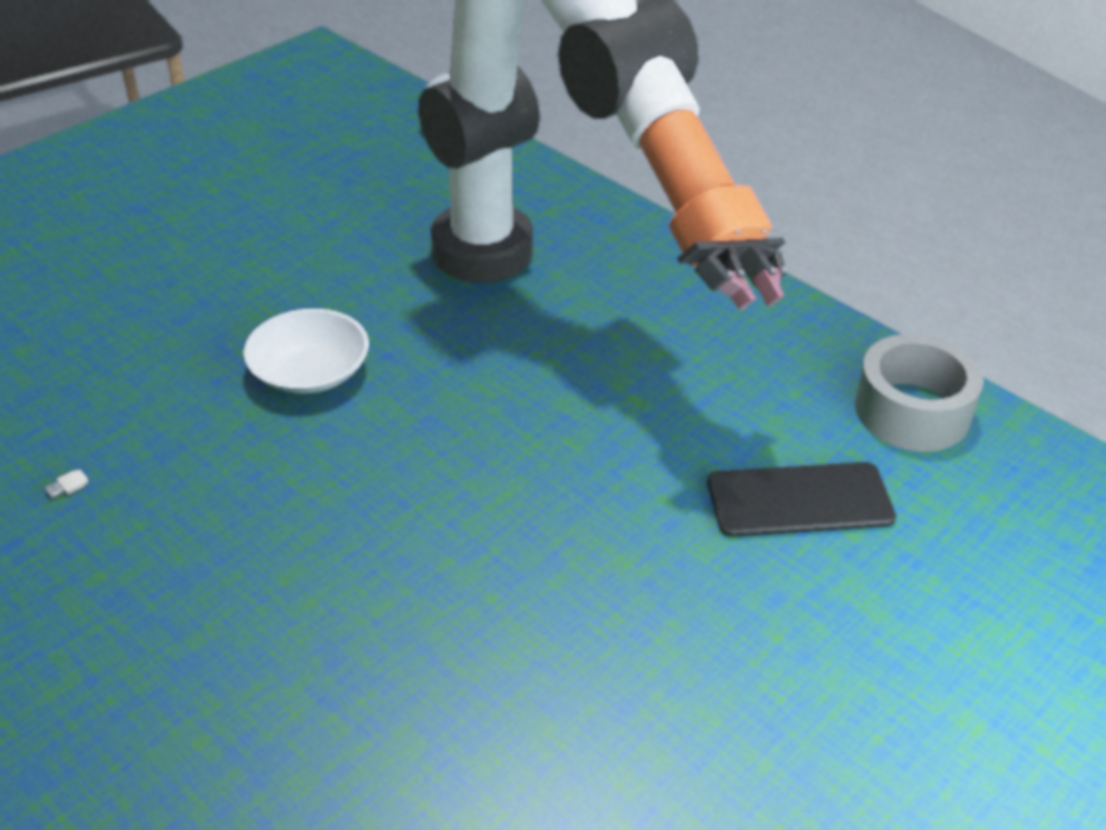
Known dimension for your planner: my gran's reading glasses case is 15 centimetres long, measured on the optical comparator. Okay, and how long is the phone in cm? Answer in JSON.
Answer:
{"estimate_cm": 14.7}
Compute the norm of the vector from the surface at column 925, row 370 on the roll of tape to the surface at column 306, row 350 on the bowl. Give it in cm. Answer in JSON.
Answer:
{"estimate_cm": 57}
